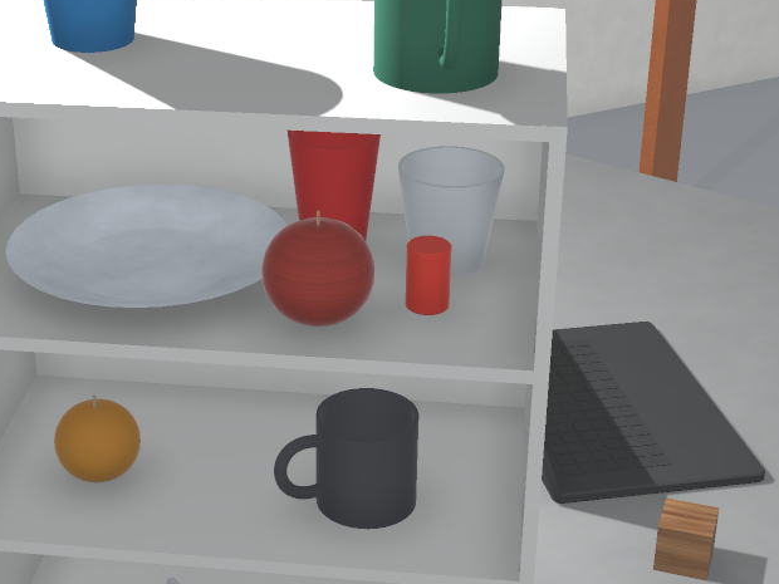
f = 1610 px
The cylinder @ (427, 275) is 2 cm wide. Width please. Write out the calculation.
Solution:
Actual size = 2.0 cm (given)
So the width is 2.0 cm.
